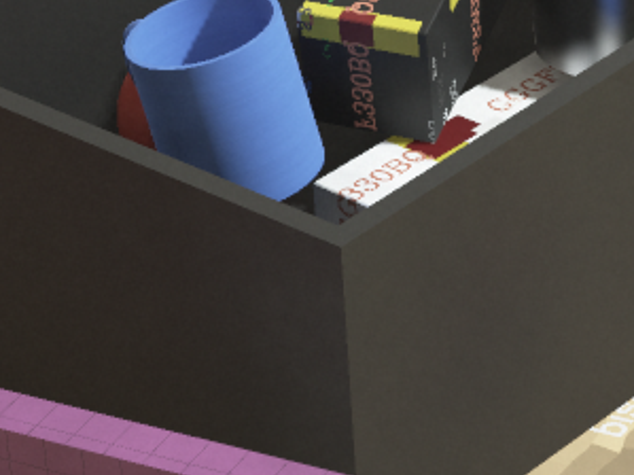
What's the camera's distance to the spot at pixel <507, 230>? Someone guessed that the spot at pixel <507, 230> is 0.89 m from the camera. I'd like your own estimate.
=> 1.79 m
